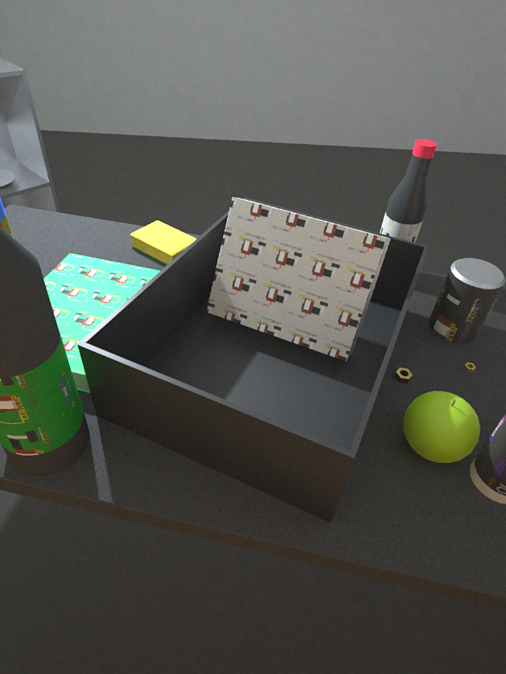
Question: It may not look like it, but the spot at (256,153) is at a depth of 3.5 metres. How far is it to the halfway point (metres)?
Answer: Going by the figure you gave, it's 1.75 metres.

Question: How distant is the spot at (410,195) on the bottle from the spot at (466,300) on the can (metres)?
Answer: Straight line: 0.19 metres.

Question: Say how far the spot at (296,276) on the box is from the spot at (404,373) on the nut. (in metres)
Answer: 0.2 metres

